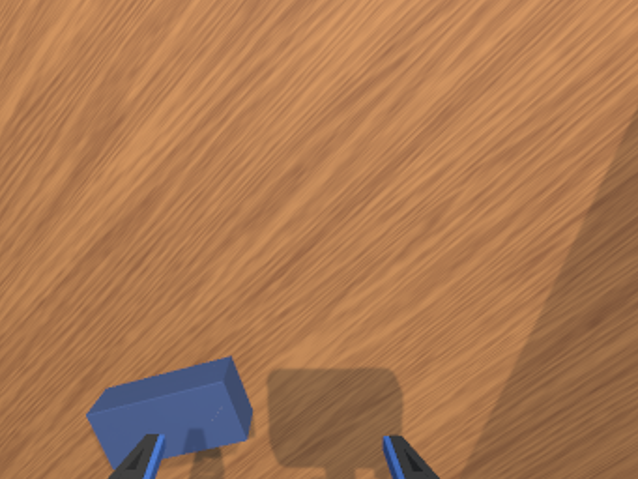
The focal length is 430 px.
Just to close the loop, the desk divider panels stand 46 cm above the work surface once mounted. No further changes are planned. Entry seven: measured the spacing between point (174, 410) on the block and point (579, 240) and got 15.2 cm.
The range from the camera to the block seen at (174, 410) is 15.1 cm.
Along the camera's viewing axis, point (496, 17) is 13.9 cm out.
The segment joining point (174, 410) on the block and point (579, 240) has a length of 15.2 cm.
